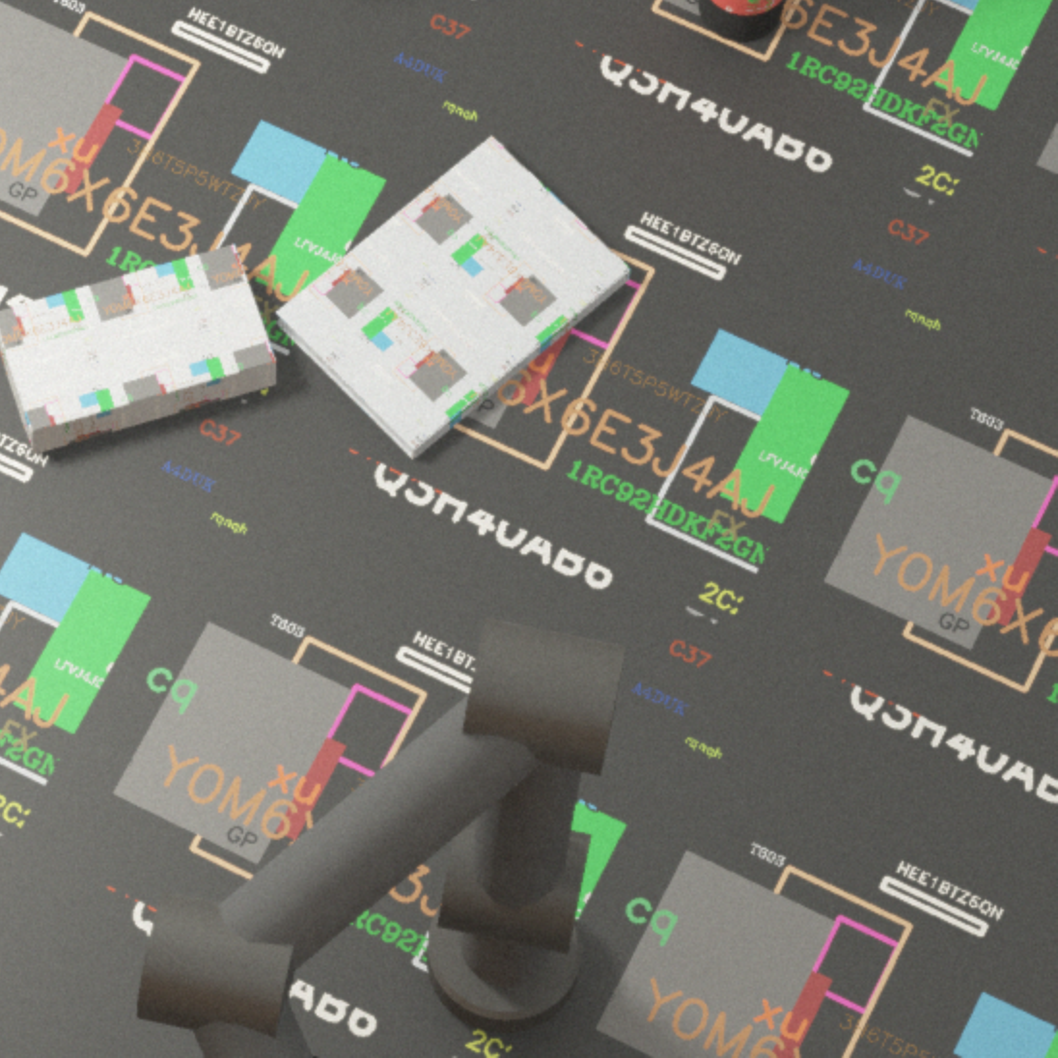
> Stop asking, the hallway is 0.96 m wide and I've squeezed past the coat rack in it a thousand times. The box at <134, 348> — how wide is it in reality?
about 0.1 m
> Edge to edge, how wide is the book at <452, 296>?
about 0.14 m
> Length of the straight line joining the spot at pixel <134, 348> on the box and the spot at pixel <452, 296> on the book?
about 0.22 m
